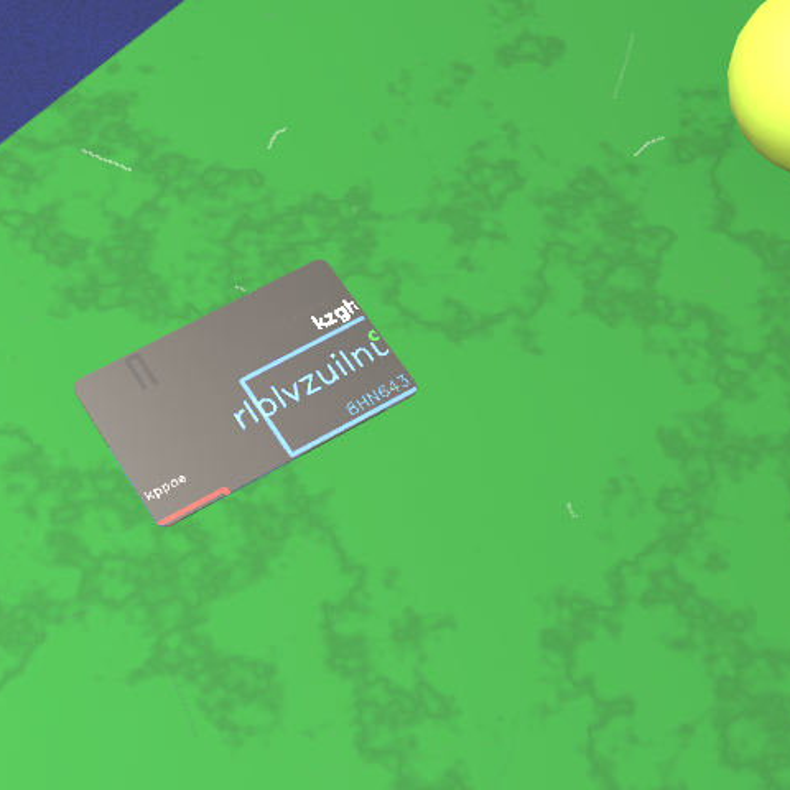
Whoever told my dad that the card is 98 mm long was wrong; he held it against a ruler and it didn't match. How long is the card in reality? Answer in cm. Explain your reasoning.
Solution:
Distance from the camera ~ 49.9 cm
Endpoints: (115, 457), (370, 321)
Span in the image = sqrt((370 - 115)**2 + (457 - 321)**2) = 289 px
Focal length ~ 1730 px
True span = distance from the camera * span in the image / focal length = 49.9 * 289 / 1730 = 8.3 cm
